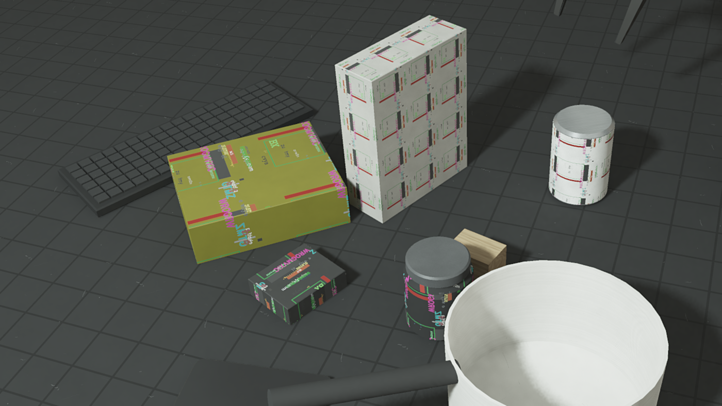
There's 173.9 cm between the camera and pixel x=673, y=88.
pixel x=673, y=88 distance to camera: 173.9 cm
